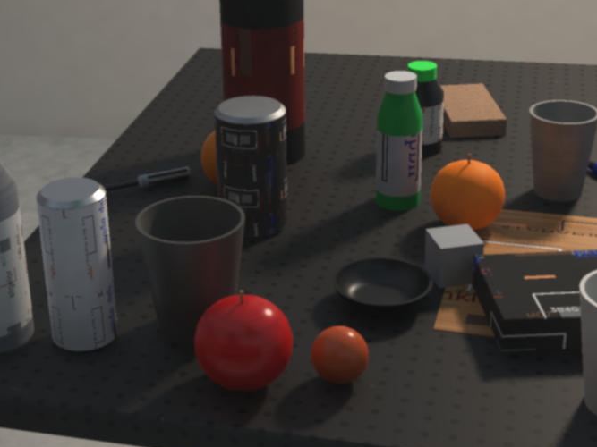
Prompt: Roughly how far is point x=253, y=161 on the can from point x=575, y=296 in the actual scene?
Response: ~308 millimetres

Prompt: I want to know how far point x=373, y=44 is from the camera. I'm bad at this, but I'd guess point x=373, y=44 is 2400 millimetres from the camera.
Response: ~3430 millimetres

